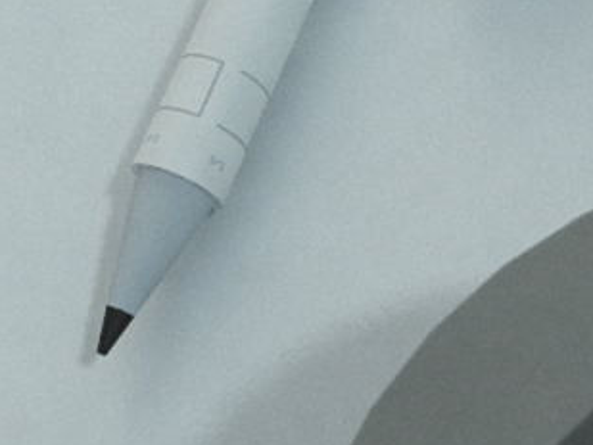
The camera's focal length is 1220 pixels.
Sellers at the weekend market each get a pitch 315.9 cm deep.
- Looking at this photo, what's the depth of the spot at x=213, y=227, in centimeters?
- The camera is 18.3 cm from the spot at x=213, y=227.
